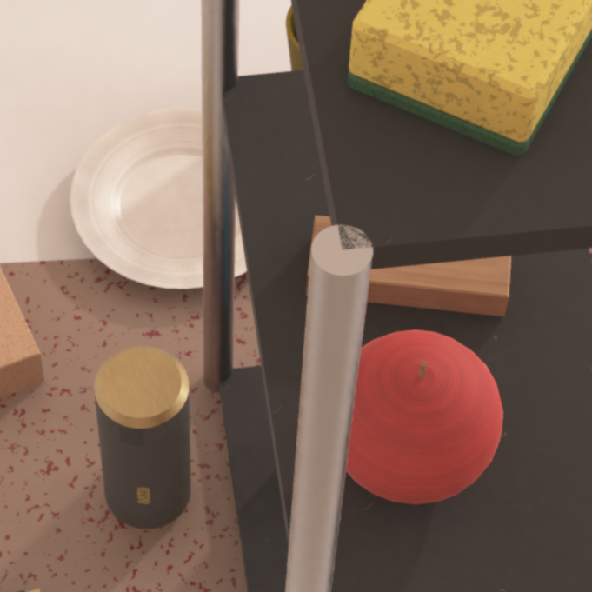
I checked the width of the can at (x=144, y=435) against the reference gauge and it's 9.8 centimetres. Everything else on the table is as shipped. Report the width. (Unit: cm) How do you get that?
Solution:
Physical size = 9.8 cm, as given
There's nothing to calculate: the width is 9.8 cm.
